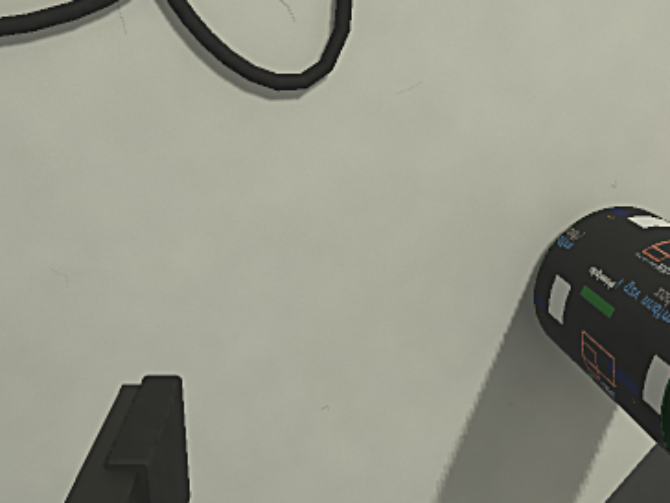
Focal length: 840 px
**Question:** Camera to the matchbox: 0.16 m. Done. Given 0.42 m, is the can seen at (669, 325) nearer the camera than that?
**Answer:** yes

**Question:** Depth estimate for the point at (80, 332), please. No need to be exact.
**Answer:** In camera coordinates, the point at (80, 332) has a depth of 0.34 m.

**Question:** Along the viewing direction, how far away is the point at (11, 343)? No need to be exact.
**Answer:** The z-distance from the camera to the point at (11, 343) is 0.34 m.

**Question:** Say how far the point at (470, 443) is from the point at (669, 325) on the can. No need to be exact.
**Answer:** Measured in 3D, the distance from the point at (669, 325) on the can to the point at (470, 443) is 0.14 m.

